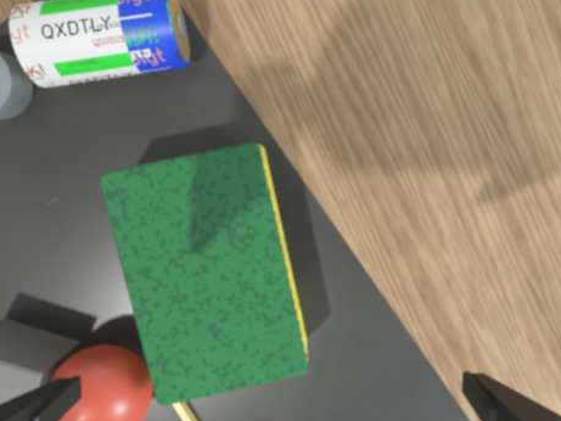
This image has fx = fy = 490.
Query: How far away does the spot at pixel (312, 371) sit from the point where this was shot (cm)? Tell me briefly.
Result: I'd say 24.1 cm.
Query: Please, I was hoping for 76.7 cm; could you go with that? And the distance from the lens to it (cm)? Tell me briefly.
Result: Maybe 24.1 cm.
